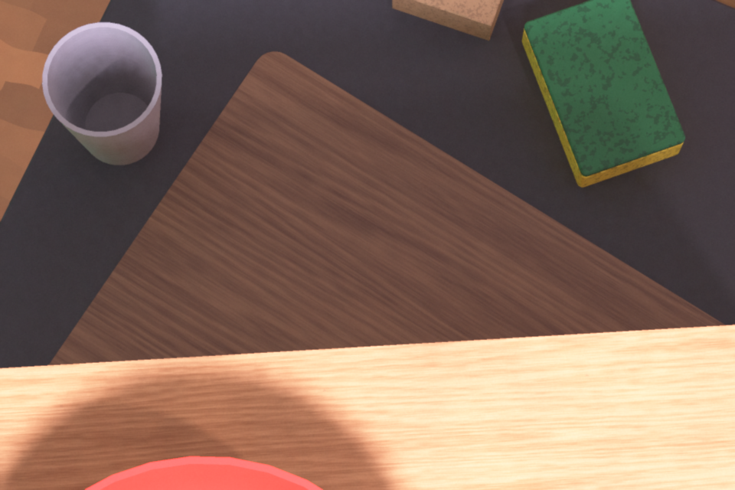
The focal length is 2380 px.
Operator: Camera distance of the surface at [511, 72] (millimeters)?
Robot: 1523mm.
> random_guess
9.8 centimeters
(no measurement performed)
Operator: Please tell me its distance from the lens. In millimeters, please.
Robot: 1523mm.
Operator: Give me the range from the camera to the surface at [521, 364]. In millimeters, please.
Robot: 1062mm.
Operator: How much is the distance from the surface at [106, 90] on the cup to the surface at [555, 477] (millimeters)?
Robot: 560mm.
